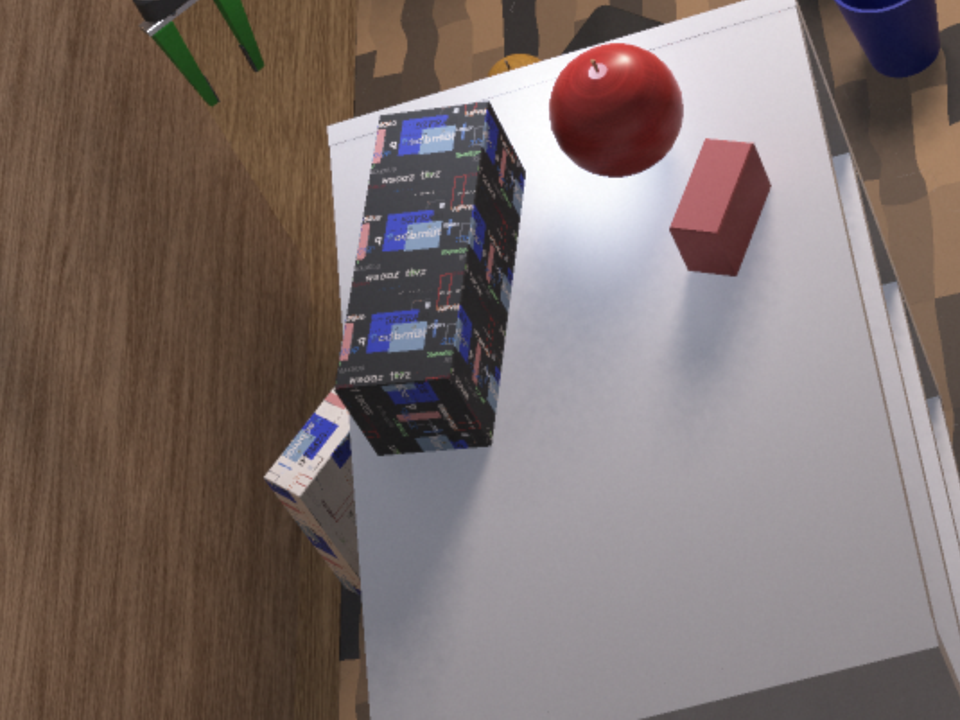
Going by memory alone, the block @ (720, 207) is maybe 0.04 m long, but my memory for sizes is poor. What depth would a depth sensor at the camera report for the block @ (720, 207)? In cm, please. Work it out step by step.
Real span ~ 7.9 cm
Edges: (696, 269), (745, 142)
Span in pixels = sqrt((745 - 696)**2 + (269 - 142)**2) = 136 px
Focal length ~ 2740 px
Distance from the camera = focal length * real span / span in pixels = 2740 * 7.9 / 136 = 159.2 cm
